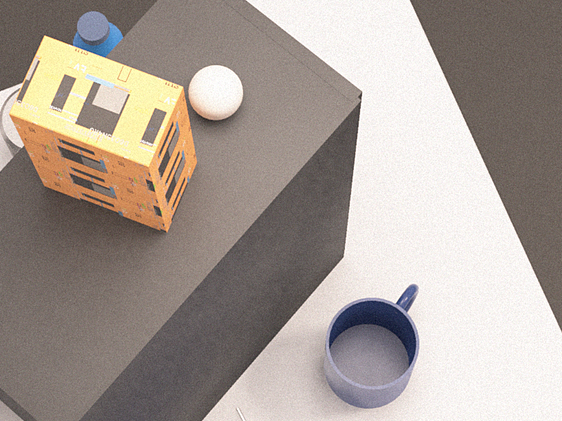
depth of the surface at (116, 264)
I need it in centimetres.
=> 126.3
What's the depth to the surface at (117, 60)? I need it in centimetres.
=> 130.4
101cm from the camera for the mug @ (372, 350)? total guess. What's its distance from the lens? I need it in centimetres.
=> 173.1
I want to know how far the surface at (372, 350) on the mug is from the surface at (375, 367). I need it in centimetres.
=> 1.7
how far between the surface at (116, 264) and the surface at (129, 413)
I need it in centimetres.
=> 16.1
